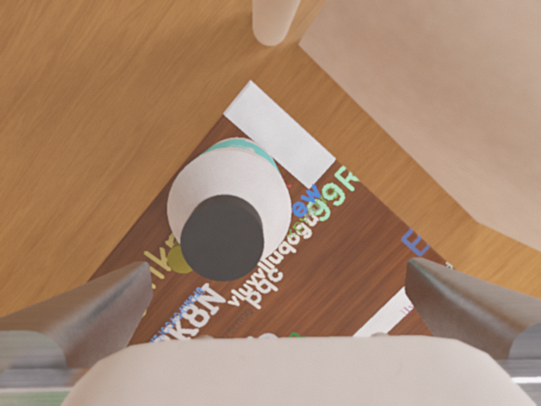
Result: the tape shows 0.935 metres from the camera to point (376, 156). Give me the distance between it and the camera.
Based on your figure, 0.935 metres.
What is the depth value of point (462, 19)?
0.334 metres from the camera.
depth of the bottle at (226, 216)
0.114 metres.
